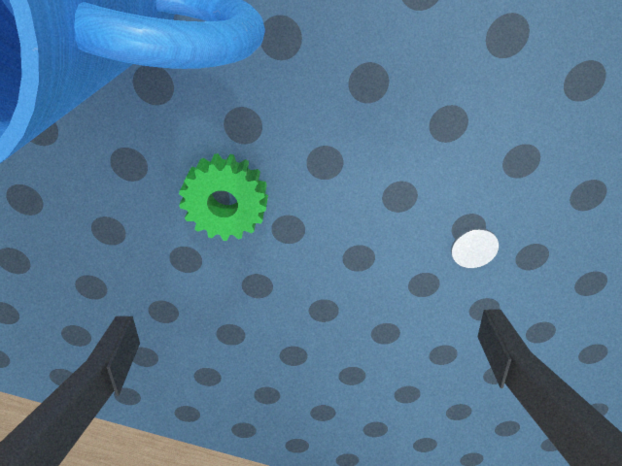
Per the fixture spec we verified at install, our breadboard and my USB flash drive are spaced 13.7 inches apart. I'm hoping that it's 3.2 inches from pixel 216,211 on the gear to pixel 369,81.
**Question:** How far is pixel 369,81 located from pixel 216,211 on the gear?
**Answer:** About 3.5 inches.

